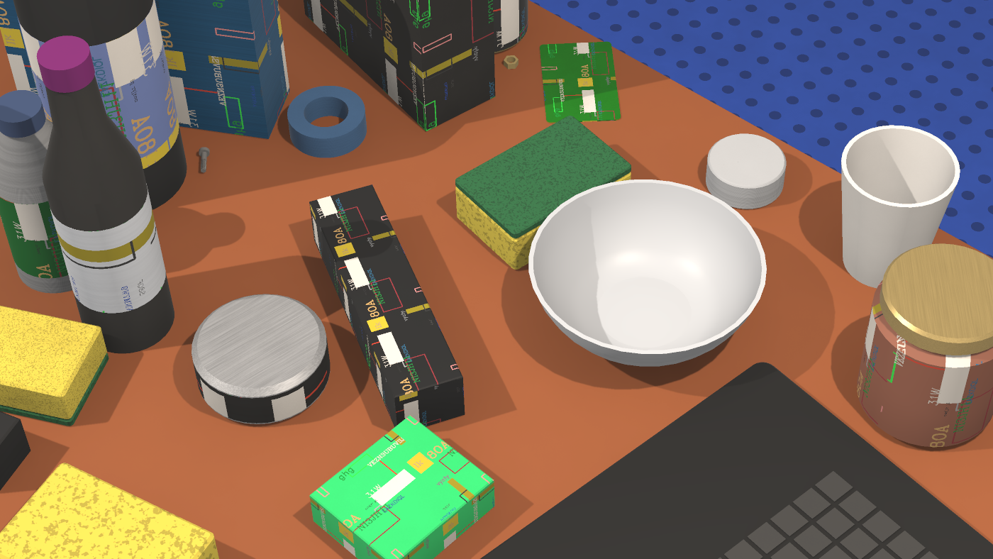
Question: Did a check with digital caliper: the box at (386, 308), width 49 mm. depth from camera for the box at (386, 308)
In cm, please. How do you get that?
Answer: True size = 4.9 cm (given)
Opposite edges: (350, 323), (423, 292)
Size in pixels = √((423 - 350)² + (323 - 292)²) = 79 px
Focal length ≈ 1900 px
Depth = focal length × true size / size in pixels = 1900 × 4.9 / 79 = 117.8 cm
